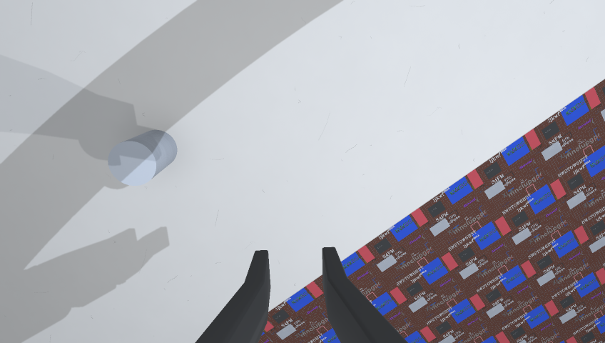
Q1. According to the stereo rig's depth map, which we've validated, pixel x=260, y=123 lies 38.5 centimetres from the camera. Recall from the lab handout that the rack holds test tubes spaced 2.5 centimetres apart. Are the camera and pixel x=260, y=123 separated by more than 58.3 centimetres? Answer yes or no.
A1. No.

